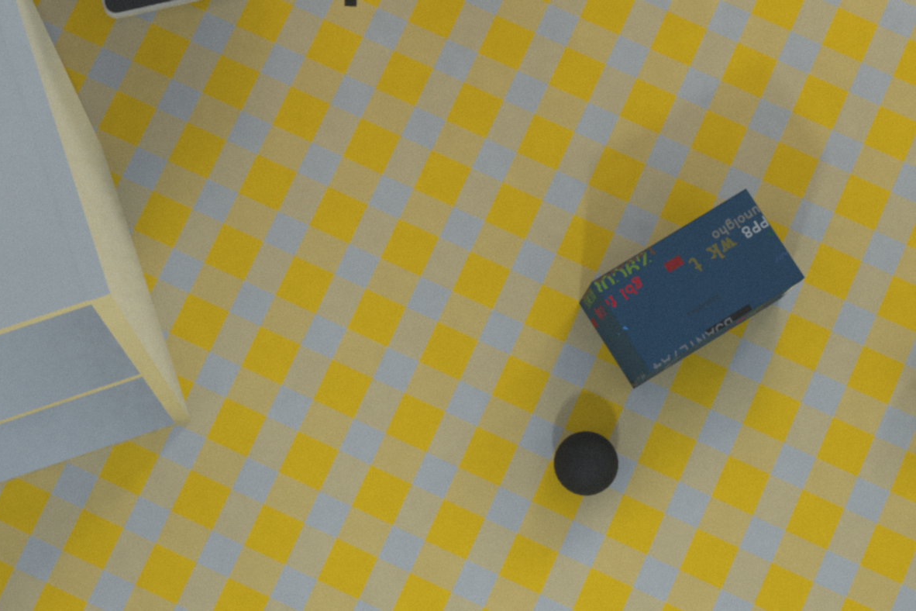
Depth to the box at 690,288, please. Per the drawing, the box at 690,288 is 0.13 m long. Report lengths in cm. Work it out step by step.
Actual size = 13.0 cm (given)
Edges: (603, 340), (776, 235)
Size in pixels = sqrt((776 - 603)^2 + (340 - 235)^2) = 202 px
Focal length ≈ 1960 px
Distance from the camera = focal length * actual size / size in pixels = 1960 * 13.0 / 202 = 126.1 cm
